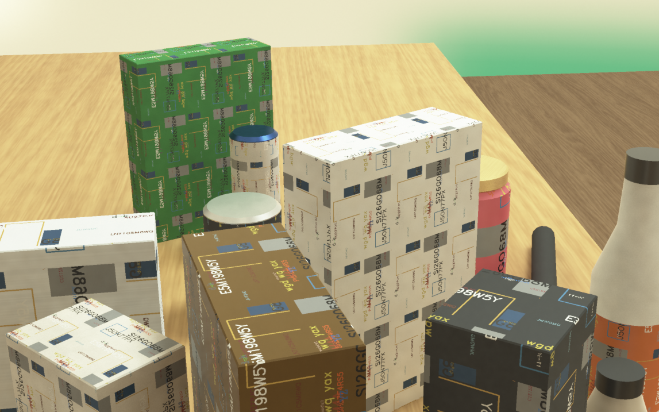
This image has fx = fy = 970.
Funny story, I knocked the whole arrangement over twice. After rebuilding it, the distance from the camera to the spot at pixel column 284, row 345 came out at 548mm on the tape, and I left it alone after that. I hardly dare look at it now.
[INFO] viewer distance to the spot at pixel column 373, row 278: 831mm.
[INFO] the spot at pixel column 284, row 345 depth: 548mm.
